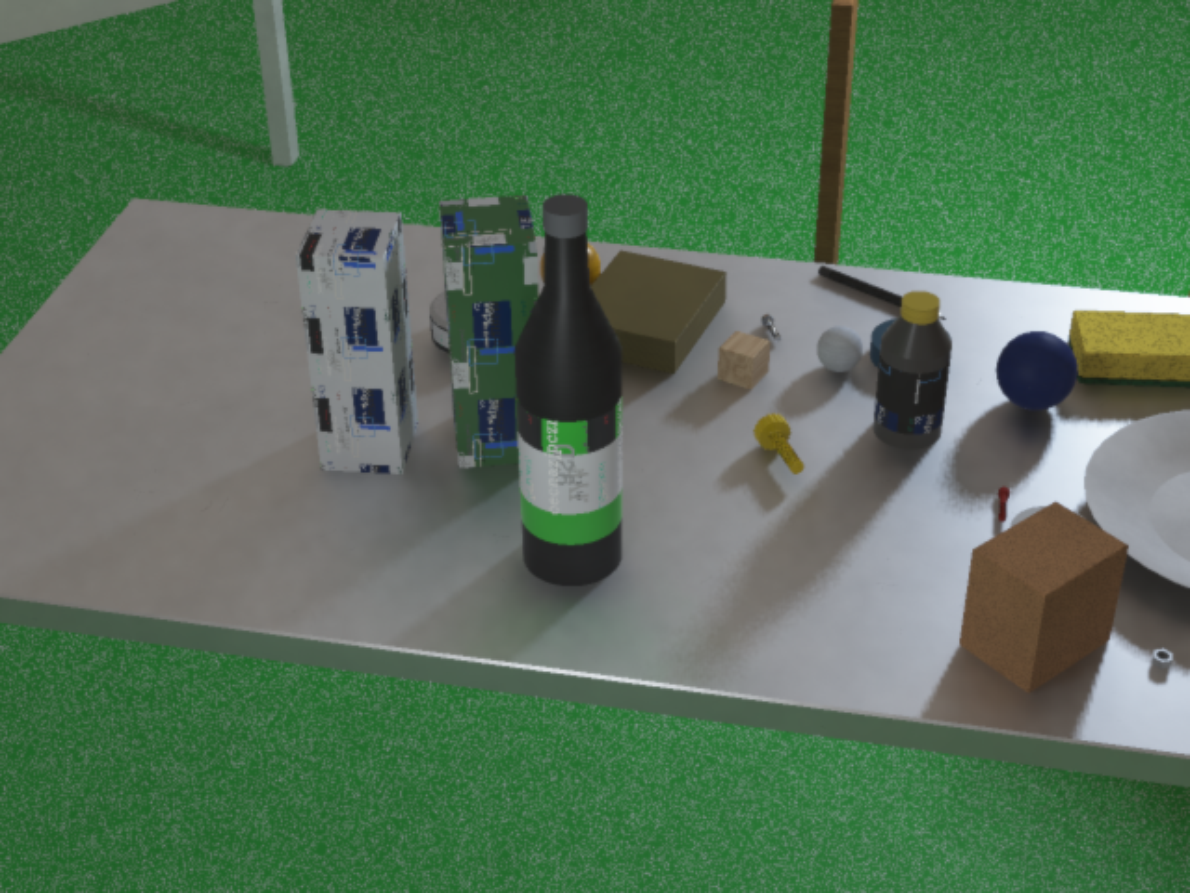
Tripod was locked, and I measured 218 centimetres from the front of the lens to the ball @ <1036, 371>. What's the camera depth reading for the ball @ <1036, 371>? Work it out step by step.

Distance: about 218.0 cm (as stated)
Answer: 218.0 cm
